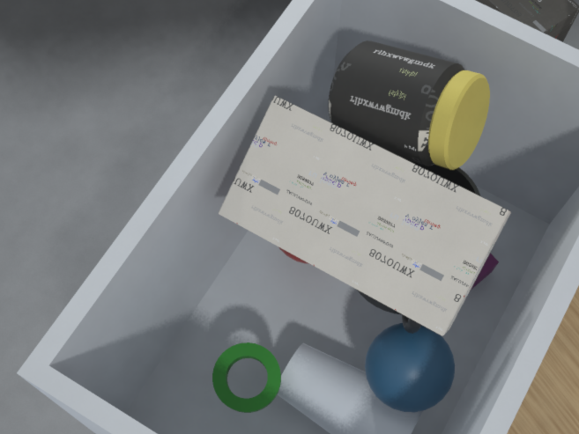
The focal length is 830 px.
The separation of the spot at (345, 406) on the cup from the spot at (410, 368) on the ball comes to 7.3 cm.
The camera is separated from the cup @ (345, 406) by 63.2 cm.
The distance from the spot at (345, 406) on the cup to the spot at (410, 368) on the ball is 7.3 cm.
